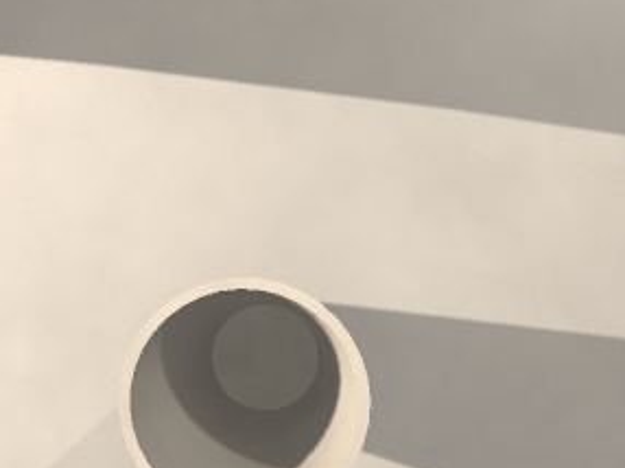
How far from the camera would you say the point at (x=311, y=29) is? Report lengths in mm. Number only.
336

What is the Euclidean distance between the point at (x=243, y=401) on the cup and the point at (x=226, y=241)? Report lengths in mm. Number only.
60

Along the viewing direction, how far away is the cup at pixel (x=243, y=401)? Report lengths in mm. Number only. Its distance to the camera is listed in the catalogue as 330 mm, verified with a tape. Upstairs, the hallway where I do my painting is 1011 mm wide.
330

